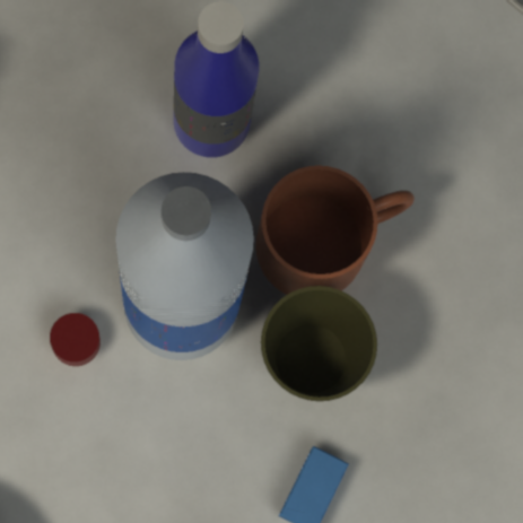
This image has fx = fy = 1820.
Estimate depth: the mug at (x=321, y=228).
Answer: That's 4.6 ft.
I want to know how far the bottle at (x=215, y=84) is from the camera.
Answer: Approximately 4.1 ft.
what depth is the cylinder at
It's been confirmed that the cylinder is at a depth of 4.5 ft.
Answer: That's given as 4.5 ft.
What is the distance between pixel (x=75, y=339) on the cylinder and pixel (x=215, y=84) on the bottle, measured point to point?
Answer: Straight line: 0.8 ft.
